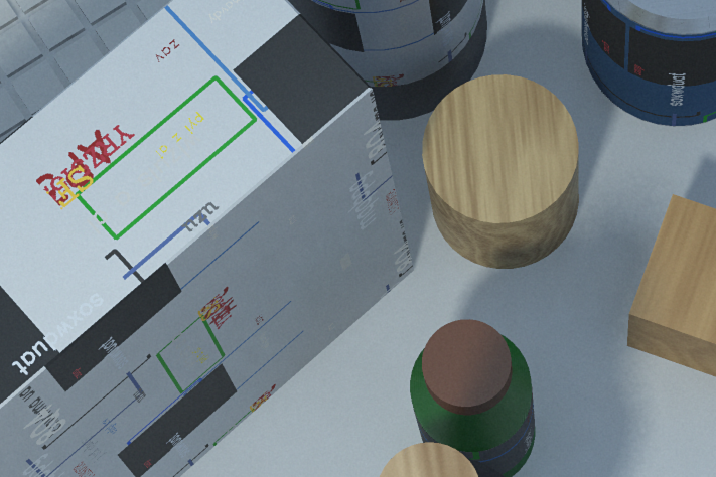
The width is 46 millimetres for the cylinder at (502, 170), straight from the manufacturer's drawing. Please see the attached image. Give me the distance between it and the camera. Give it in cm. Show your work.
Physical size = 4.6 cm, as given
Endpoints: (425, 171), (578, 171)
Apparent size = 578 - 425 = 153 px
Focal length: about 2660 px
Depth = focal length * physical size / apparent size = 2660 * 4.6 / 153 = 80.0 cm
